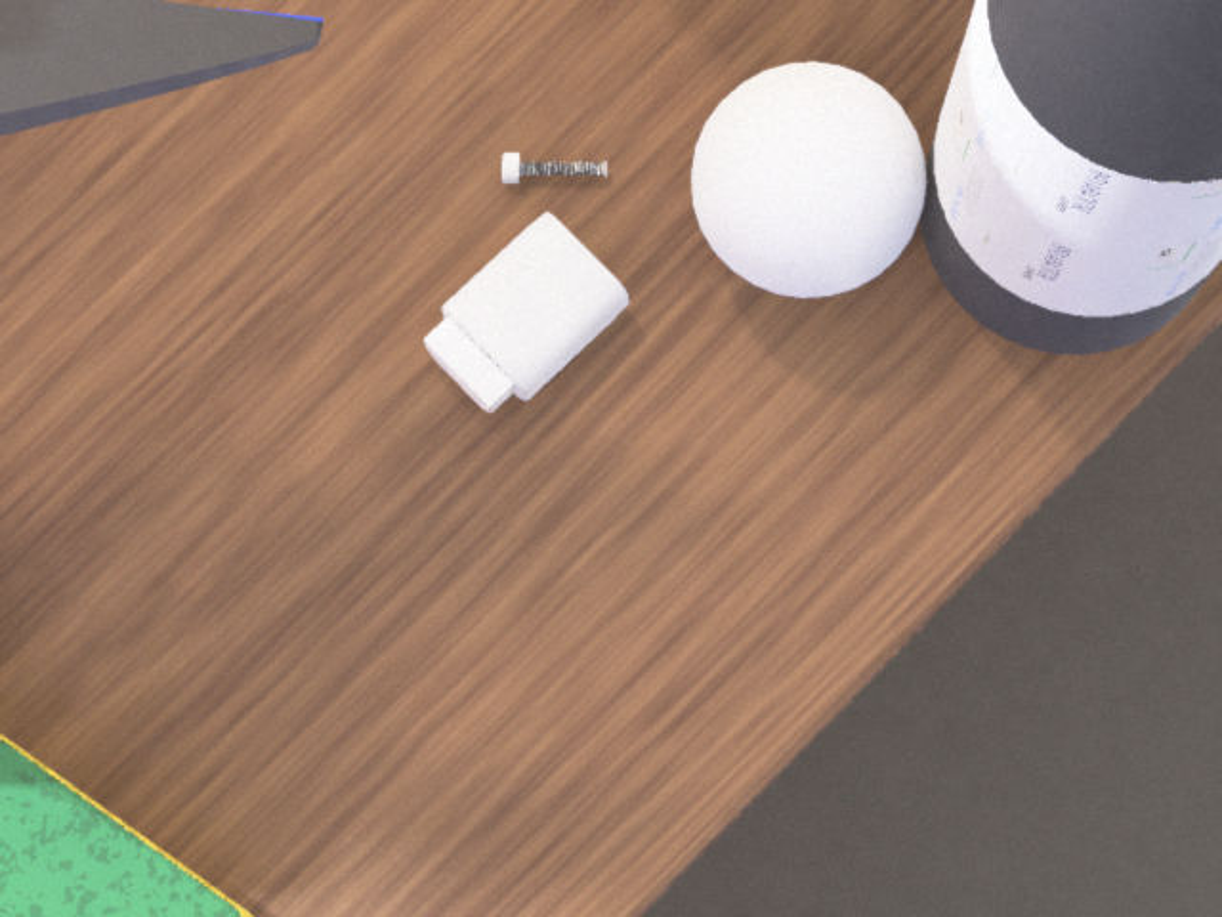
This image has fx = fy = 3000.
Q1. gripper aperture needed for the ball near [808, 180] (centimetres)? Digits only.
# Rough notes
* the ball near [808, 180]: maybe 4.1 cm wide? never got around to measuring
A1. 5.5

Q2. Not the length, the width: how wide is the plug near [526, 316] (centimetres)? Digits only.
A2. 3

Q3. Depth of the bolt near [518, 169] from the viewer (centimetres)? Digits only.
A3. 75.1

